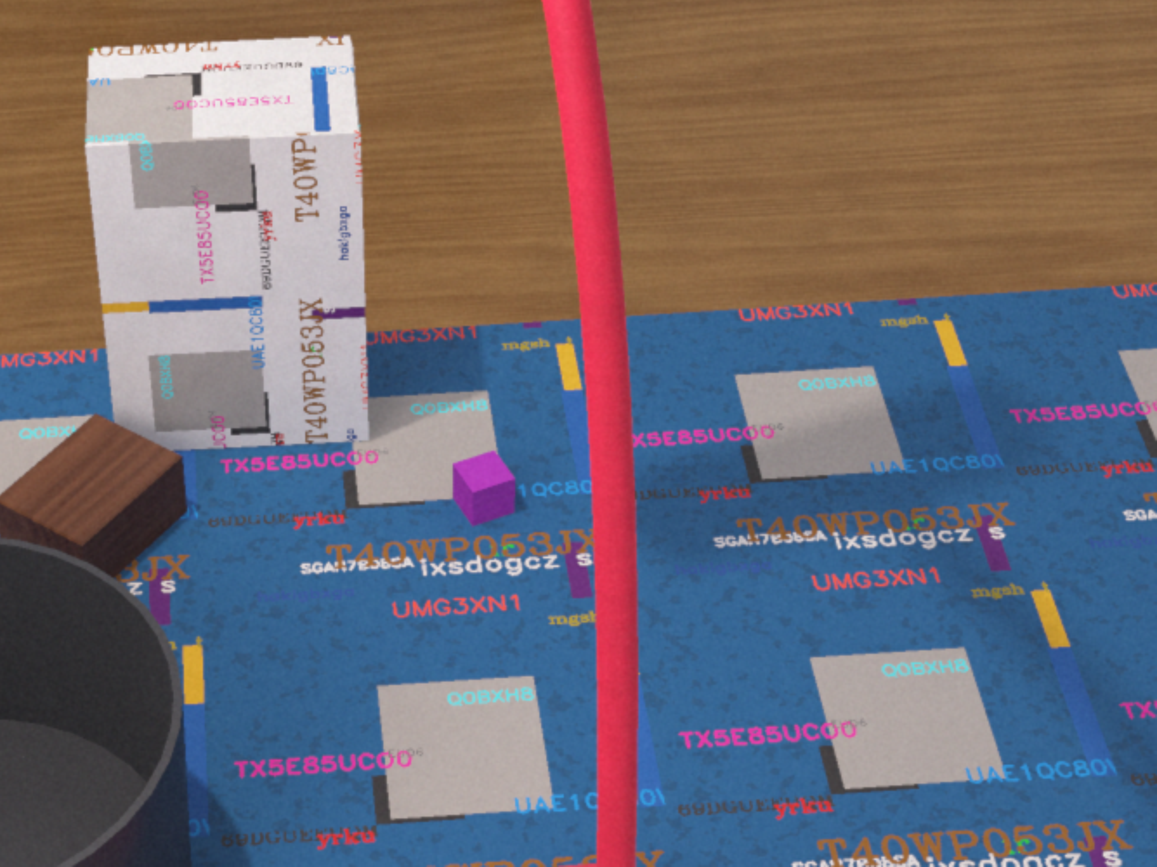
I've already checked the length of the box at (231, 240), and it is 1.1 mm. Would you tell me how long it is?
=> I think there's been a mix-up: it looks like 172 mm, not 1.1 mm.
